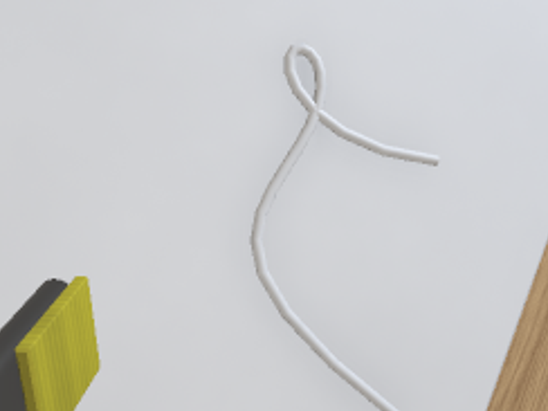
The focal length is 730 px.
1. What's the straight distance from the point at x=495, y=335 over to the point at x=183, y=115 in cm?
17cm.
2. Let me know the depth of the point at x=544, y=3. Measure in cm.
34.2cm.
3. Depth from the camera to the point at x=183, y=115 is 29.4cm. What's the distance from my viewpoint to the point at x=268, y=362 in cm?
29.4cm.
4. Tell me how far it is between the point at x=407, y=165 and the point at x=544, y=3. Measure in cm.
10.4cm.
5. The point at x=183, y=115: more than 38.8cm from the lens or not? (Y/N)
N.
